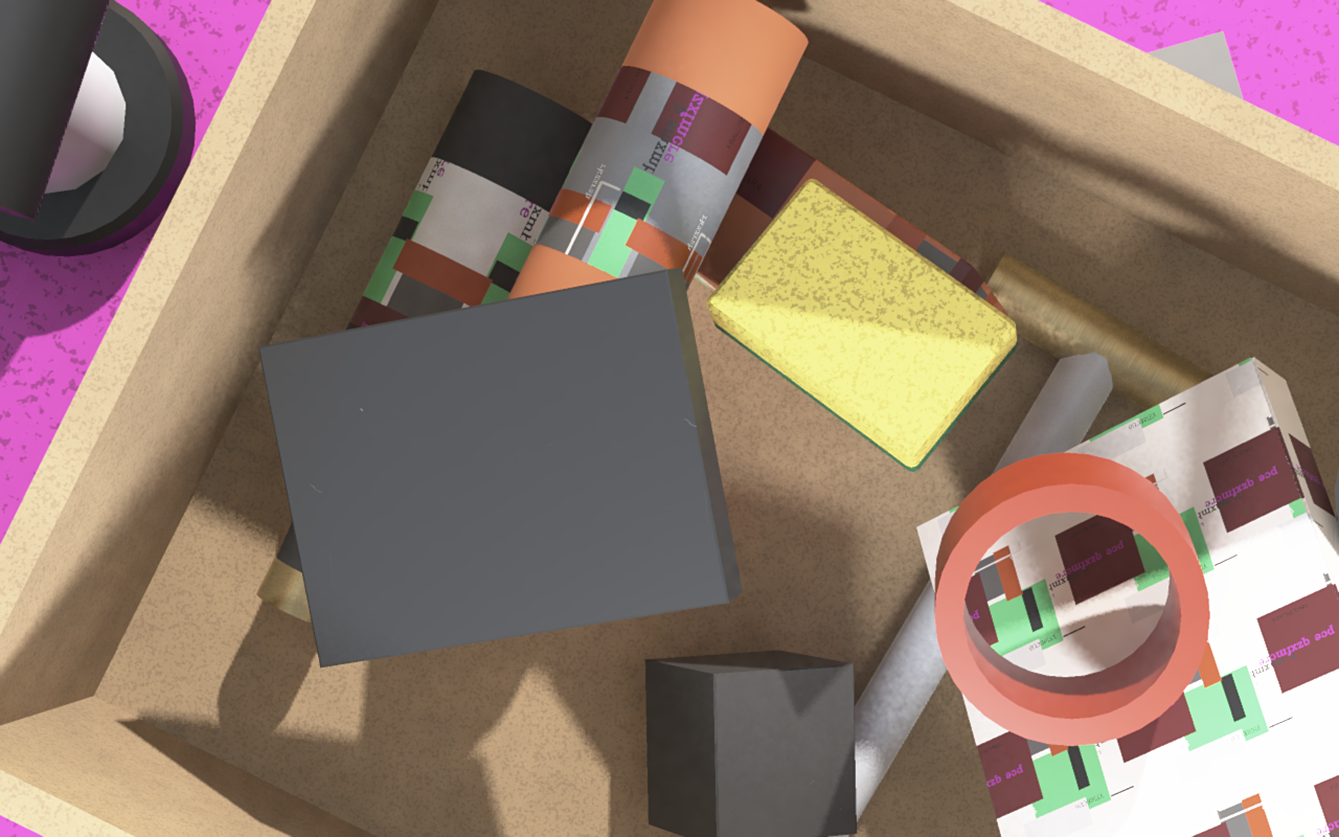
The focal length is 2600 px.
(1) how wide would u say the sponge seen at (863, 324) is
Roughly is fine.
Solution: 7 centimeters
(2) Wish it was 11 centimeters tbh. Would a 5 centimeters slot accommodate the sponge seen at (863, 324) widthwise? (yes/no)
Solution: No
